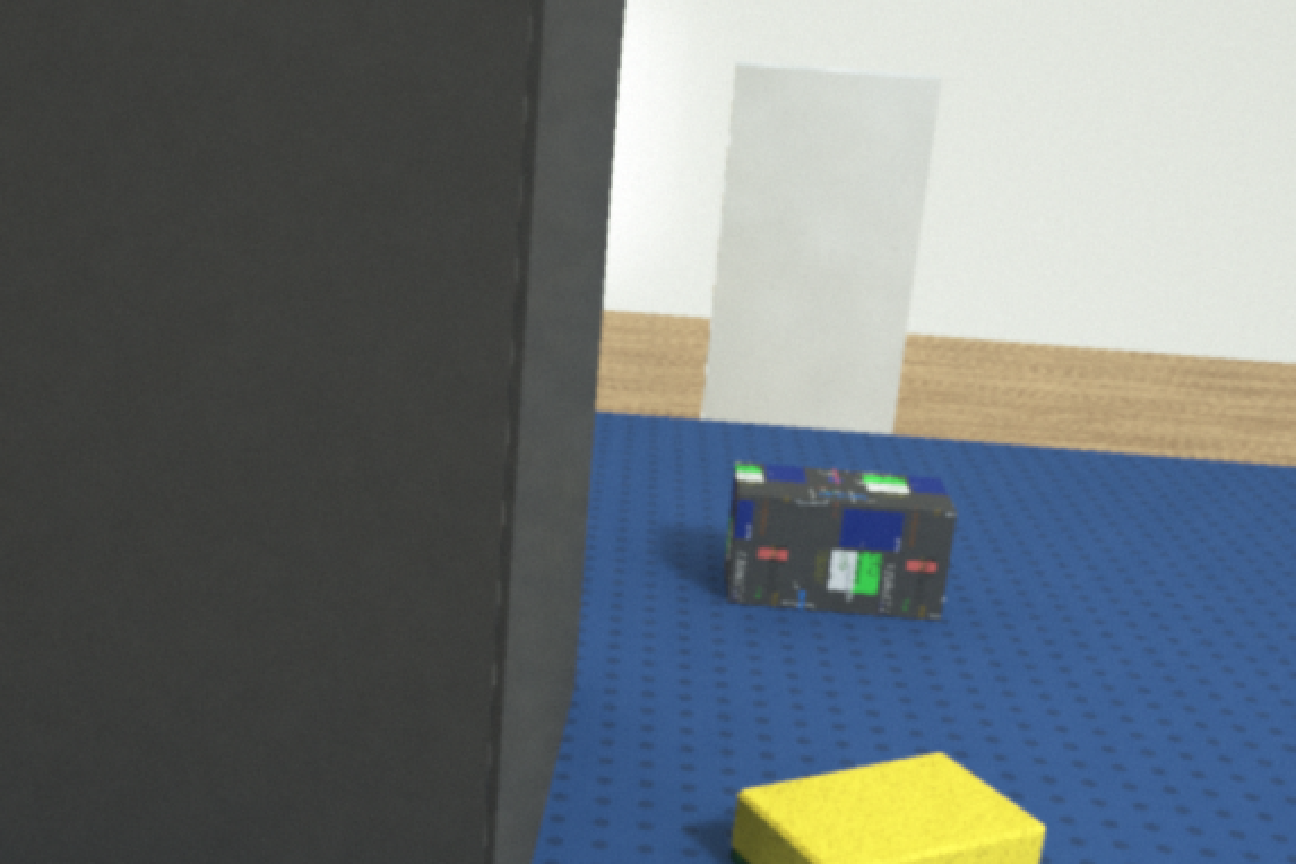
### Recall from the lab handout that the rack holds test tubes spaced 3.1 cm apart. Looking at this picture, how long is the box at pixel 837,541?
about 13.3 cm

